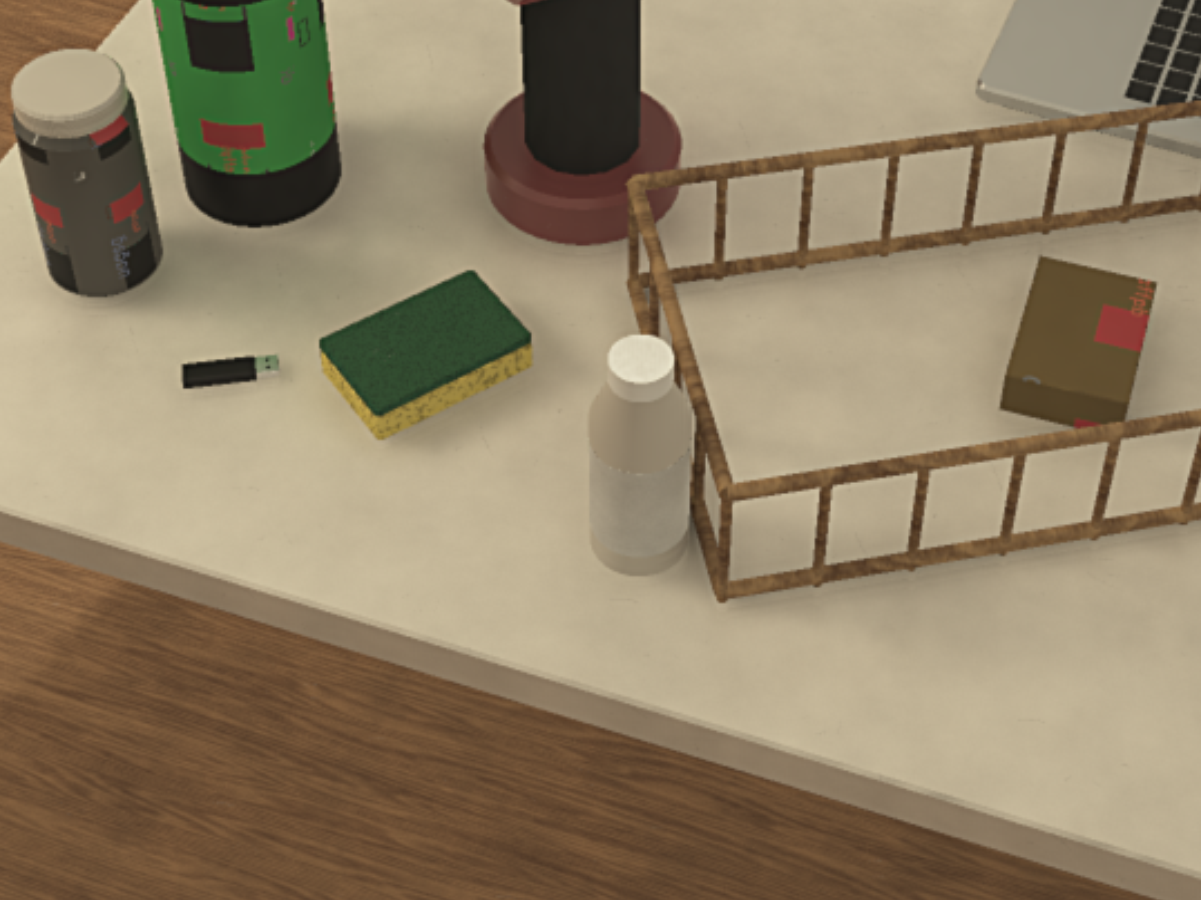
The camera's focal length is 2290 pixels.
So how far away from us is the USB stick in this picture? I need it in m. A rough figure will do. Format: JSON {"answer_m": 1.18}
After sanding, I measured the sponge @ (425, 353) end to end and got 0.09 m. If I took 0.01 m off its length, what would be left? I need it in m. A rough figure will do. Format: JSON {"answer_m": 0.08}
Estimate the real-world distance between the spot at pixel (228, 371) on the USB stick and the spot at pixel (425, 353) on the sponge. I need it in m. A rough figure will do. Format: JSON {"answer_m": 0.1}
